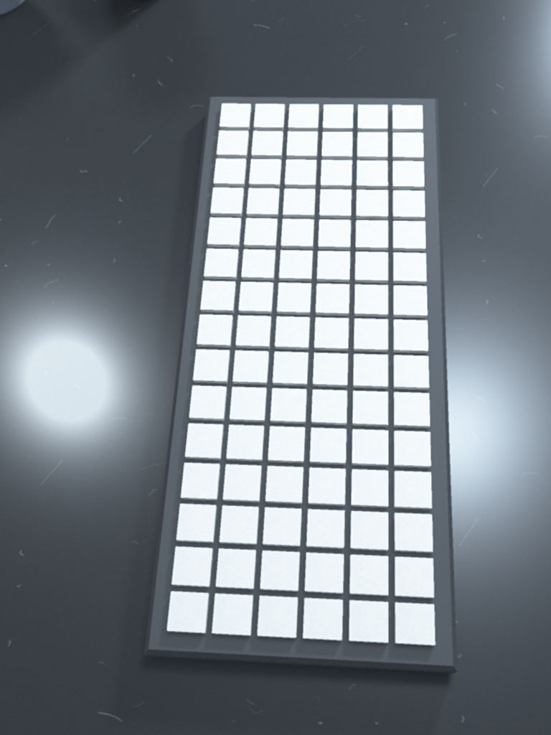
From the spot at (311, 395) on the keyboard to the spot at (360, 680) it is 127 millimetres.
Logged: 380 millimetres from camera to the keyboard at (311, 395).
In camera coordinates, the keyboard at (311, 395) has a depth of 380 millimetres.
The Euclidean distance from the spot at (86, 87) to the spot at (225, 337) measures 201 millimetres.
